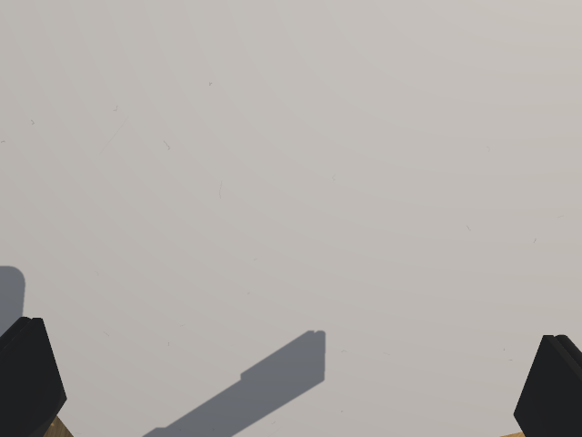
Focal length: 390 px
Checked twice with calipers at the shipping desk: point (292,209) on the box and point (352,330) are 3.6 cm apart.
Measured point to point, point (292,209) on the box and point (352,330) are 3.6 cm apart.
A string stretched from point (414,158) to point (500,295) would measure 4.2 cm.
